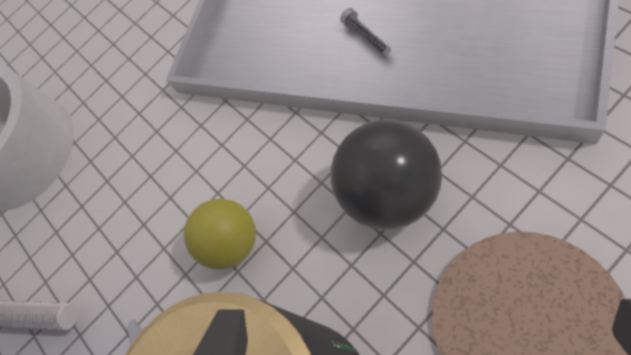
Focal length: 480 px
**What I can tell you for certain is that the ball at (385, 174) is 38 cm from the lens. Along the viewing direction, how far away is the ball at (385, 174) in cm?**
38

